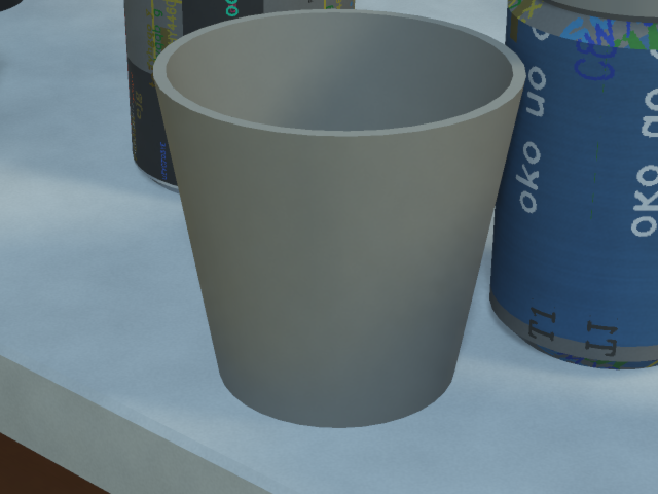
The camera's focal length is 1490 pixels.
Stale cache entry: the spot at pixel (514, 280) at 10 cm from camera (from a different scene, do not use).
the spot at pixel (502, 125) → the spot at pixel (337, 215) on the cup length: 4.4 cm
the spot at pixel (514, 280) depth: 38.6 cm
